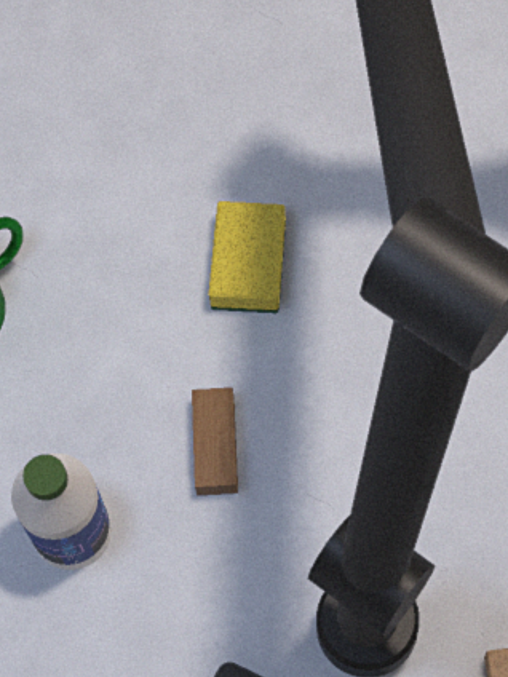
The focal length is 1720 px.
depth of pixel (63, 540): 1.25 m
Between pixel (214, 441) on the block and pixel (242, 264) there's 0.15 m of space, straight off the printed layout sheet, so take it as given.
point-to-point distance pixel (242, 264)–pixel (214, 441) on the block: 0.15 m
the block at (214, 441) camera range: 1.34 m
